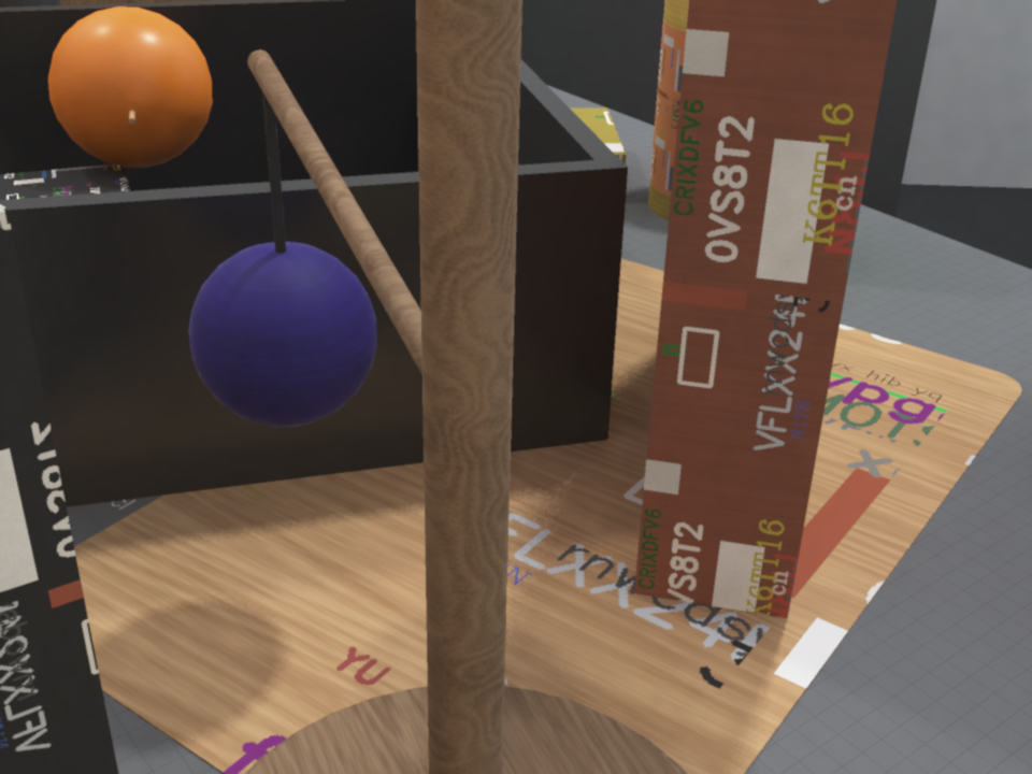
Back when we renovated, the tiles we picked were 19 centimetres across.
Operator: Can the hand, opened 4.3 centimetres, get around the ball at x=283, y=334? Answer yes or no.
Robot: No
